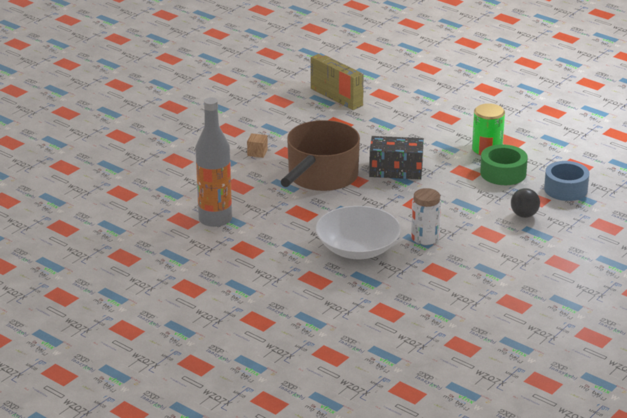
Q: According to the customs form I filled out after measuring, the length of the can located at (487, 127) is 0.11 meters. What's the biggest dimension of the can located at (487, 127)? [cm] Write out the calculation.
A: True size ≈ 11.0 cm (your figure)
No estimate is needed, so the answer is 11.0 cm.
